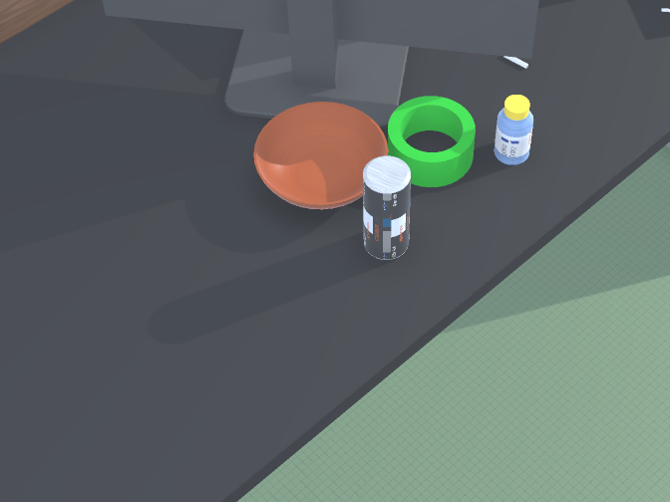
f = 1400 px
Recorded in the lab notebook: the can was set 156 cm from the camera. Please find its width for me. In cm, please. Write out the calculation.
Distance = 156.0 cm (your figure)
Edges: (363, 207), (409, 207)
Size in the image = 409 - 363 = 46 px
Actual size = distance * size in the image / focal length = 156.0 * 46 / 1400 = 5.1 cm
